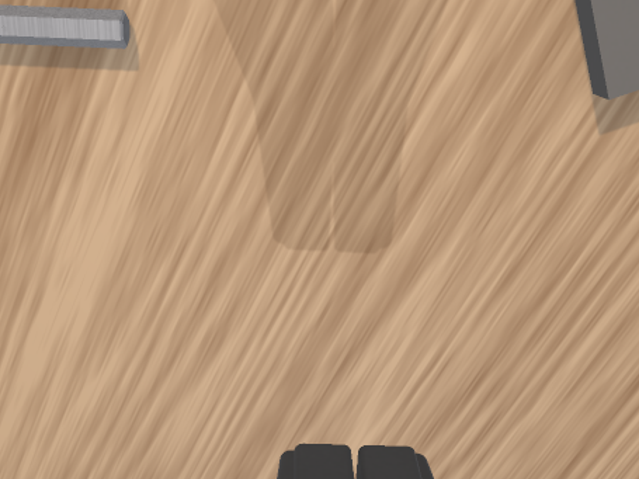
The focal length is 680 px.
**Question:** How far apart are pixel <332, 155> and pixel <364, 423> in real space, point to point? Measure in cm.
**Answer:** around 5.7 centimeters

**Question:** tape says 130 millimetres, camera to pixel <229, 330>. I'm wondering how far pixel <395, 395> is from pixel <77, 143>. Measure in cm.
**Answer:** around 7.6 centimeters

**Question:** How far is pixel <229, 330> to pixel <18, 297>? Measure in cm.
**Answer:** around 4 centimeters

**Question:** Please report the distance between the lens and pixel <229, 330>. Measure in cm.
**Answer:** 13 centimeters

